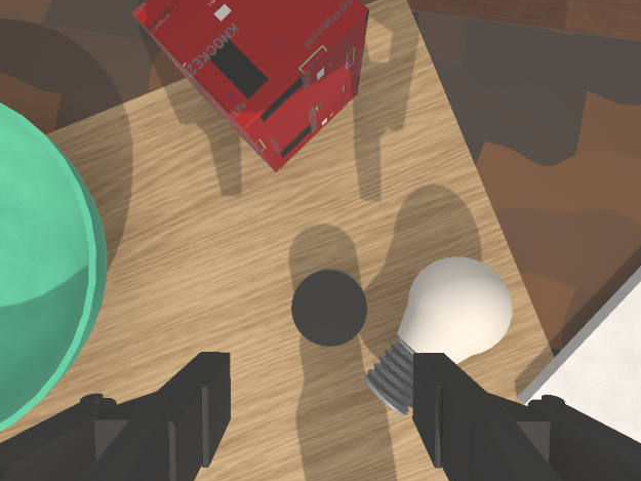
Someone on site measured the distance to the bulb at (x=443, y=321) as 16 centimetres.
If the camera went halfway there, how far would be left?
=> 8 centimetres
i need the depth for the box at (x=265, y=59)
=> approximately 13.5 centimetres
